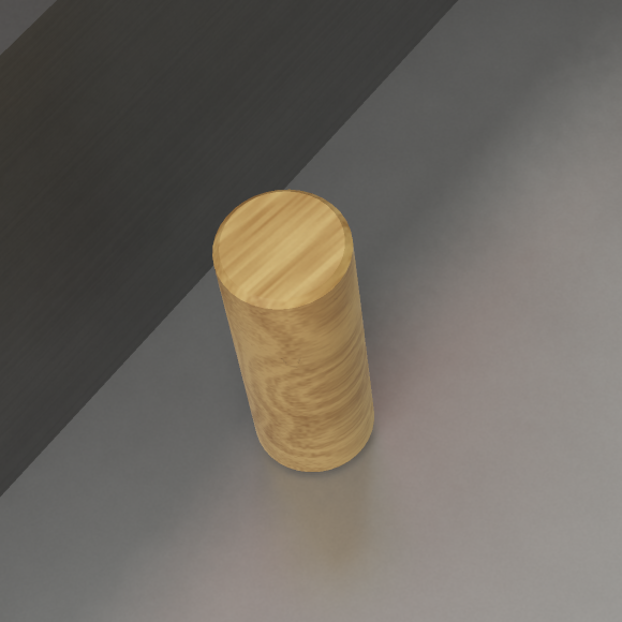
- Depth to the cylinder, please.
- 0.364 m.
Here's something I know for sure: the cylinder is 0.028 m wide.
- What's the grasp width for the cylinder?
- 0.028 m.
